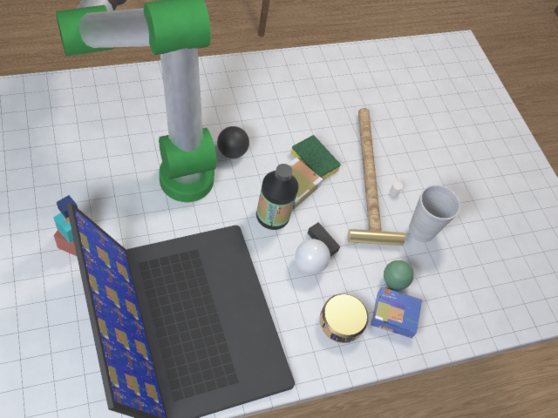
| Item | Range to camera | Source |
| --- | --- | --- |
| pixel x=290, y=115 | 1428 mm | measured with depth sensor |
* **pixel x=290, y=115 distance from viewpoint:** 1428 mm
